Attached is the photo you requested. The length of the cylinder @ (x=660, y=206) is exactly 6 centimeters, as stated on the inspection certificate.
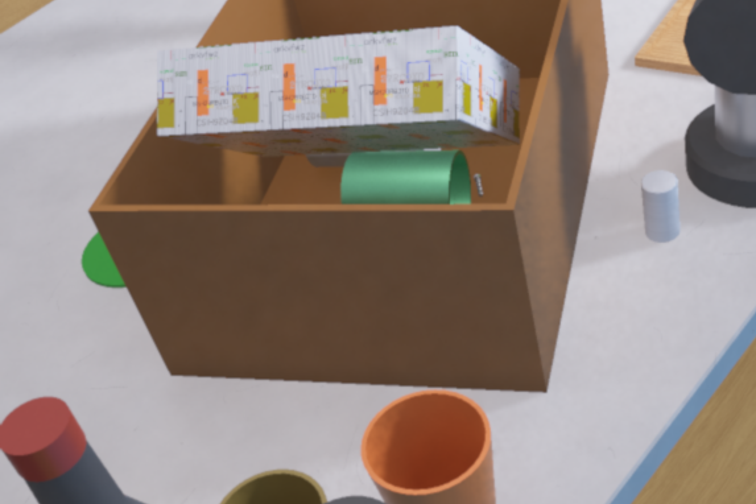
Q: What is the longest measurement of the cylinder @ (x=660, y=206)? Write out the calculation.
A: Physical size ≈ 6.0 cm (from the question)
Answer: 6.0 cm
